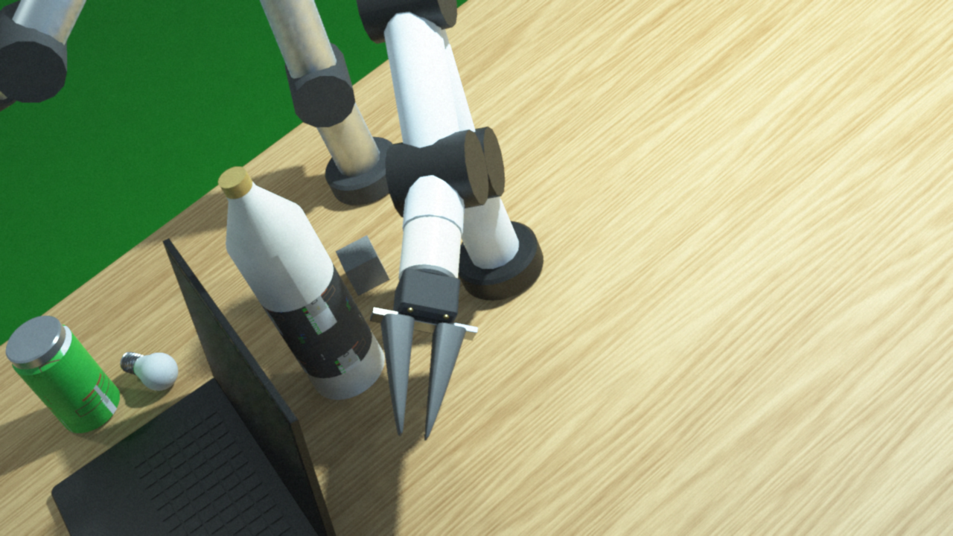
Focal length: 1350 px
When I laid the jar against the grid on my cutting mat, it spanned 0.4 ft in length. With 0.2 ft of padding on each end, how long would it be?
0.8 ft

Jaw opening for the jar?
0.2 ft

